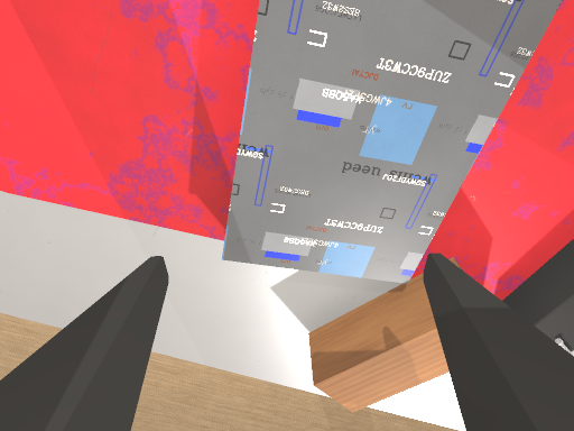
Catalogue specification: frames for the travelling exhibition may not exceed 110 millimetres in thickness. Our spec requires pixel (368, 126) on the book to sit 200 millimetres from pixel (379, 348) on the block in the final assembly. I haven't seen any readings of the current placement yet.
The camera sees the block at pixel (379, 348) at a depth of 262 millimetres.
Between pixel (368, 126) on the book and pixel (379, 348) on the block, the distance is 156 millimetres.
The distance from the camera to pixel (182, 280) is 277 millimetres.
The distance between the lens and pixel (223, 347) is 325 millimetres.
